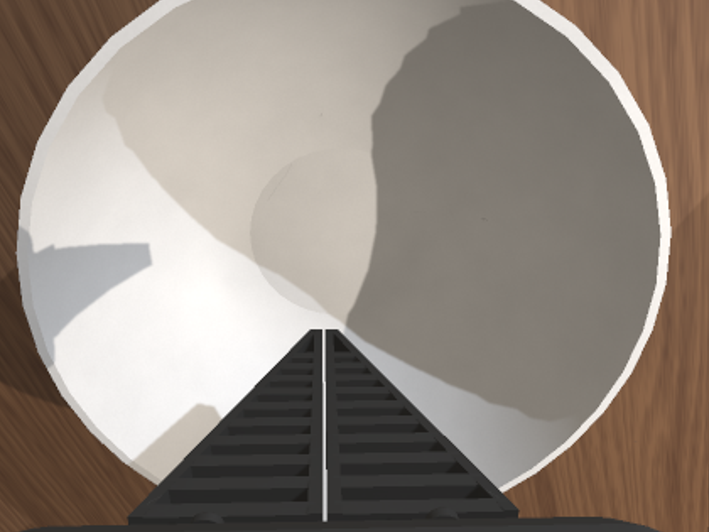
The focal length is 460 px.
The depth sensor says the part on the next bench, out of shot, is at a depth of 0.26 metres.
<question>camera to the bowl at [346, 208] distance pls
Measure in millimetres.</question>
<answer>Approx. 203 mm</answer>
